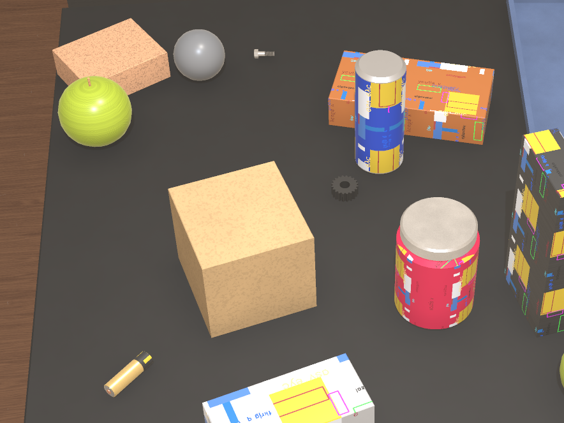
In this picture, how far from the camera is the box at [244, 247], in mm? 1116 millimeters
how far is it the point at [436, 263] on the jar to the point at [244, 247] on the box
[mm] 177 millimeters
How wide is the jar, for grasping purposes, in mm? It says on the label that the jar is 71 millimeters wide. 71 millimeters
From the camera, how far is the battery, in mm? 1058 millimeters
